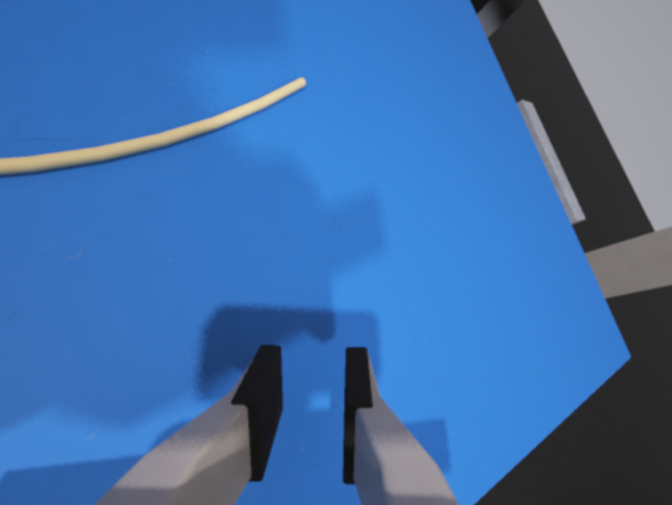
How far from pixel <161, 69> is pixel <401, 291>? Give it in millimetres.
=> From pixel <401, 291> to pixel <161, 69> it is 143 millimeters.
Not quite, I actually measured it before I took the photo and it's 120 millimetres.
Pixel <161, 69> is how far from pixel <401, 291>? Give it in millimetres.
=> Pixel <401, 291> and pixel <161, 69> are 120 millimeters apart.
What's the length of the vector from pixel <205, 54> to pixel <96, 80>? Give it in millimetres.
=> From pixel <205, 54> to pixel <96, 80> it is 41 millimeters.
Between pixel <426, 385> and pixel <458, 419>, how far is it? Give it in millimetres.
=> The vector from pixel <458, 419> to pixel <426, 385> has a length of 20 millimeters.
